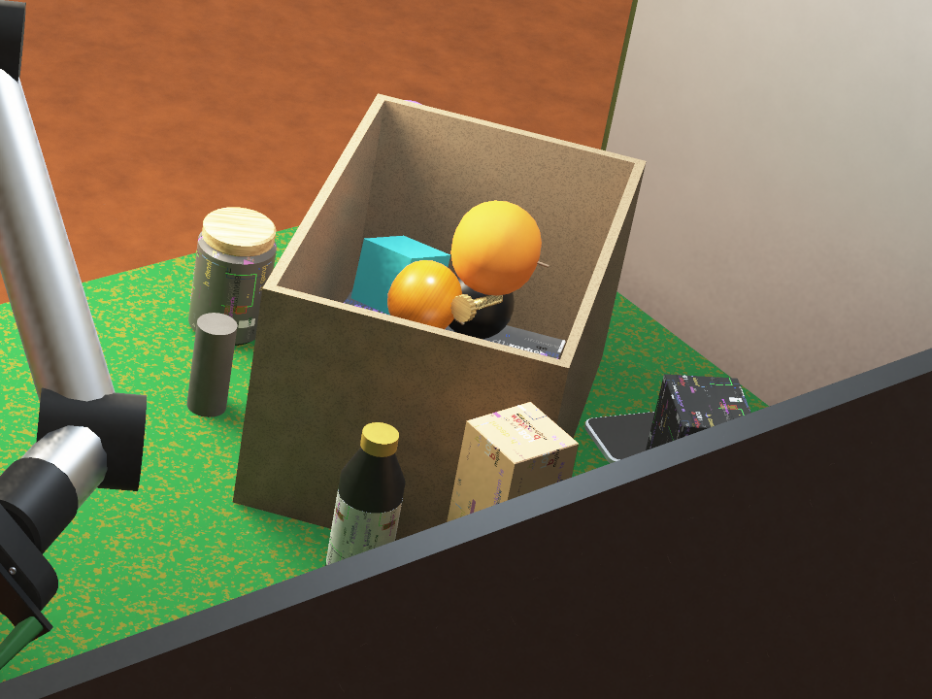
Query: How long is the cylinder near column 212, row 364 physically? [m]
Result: It's about 0.1 m long.
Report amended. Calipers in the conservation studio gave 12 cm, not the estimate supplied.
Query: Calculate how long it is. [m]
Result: 0.12 m end to end.
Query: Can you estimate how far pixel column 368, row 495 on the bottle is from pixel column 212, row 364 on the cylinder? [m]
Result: I get 0.34 m.
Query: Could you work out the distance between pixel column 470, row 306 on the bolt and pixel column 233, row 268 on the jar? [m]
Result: It comes to 0.32 m.
